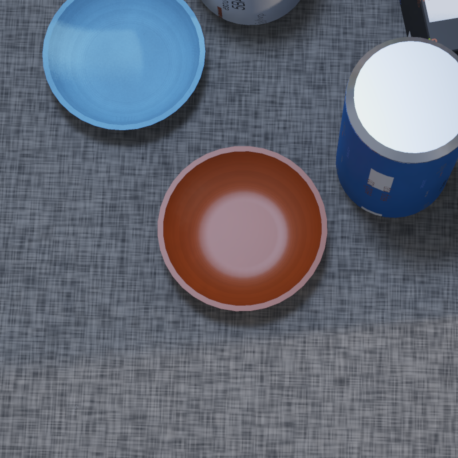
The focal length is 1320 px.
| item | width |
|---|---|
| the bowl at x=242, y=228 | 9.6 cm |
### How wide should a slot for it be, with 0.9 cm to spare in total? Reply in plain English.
Going by the figure you gave, it's 10.5 cm.

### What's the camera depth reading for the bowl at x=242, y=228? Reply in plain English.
The camera is 77.1 cm from the bowl at x=242, y=228.

